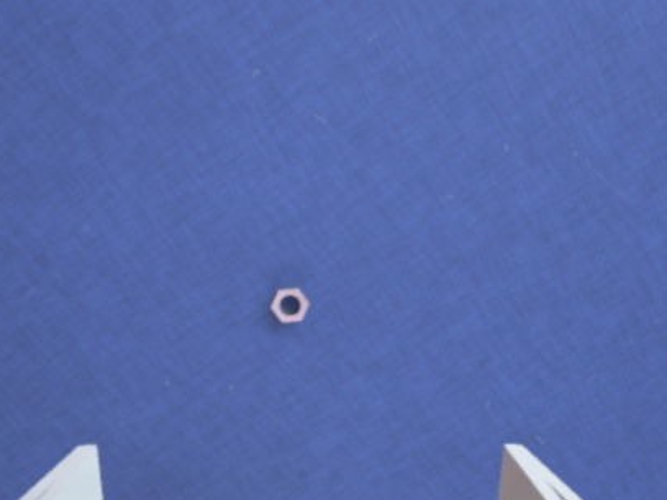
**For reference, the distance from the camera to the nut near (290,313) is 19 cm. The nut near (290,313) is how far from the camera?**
19 cm.

